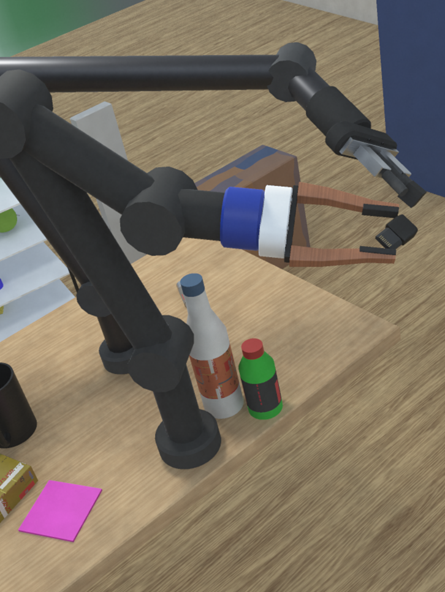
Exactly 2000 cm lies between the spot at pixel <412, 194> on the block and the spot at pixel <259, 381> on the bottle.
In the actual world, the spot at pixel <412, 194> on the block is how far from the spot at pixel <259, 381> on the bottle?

I think there's been a mix-up: it looks like 32.6 cm, not 2000 cm.

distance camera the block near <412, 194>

97.4 cm

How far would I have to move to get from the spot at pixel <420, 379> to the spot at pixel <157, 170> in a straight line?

162.1 cm

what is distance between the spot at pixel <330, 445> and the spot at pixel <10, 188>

132.9 cm

